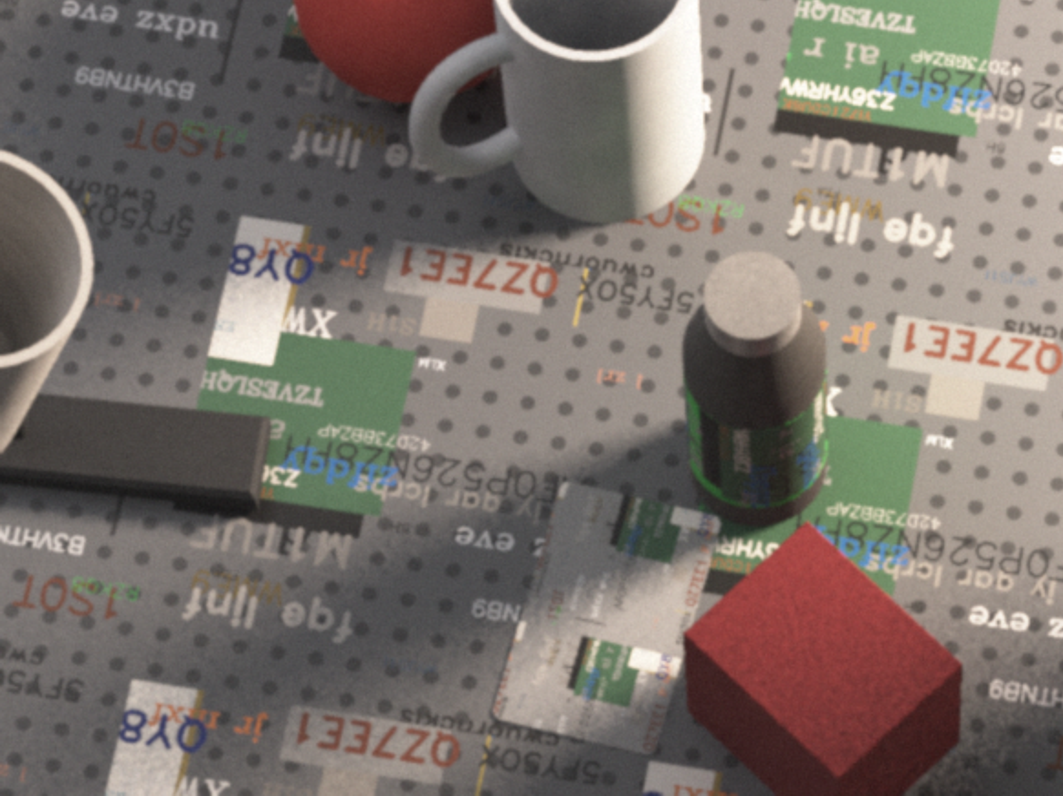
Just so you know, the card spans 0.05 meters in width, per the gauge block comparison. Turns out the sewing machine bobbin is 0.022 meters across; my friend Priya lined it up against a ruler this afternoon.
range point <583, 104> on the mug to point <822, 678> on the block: 0.2 meters.
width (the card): 0.05 meters.
